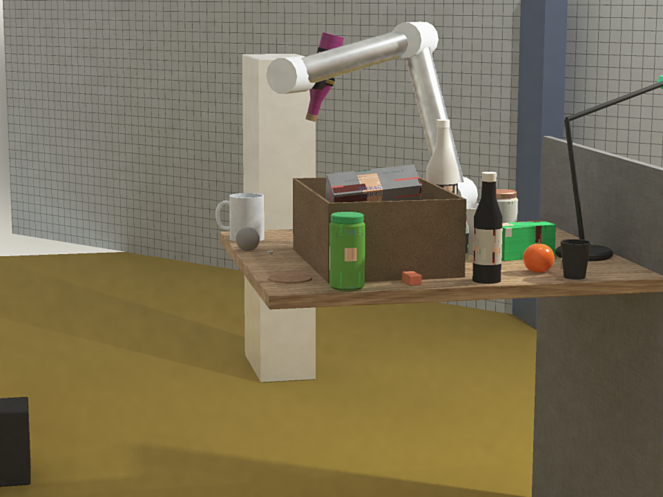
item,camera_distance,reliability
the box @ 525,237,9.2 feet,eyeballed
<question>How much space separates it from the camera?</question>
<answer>Around 10.3 feet.</answer>
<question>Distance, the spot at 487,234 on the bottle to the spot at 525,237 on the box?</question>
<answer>Around 1 foot.</answer>
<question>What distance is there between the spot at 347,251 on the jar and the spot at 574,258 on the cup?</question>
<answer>Around 1.6 feet.</answer>
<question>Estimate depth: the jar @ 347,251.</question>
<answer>Around 9.2 feet.</answer>
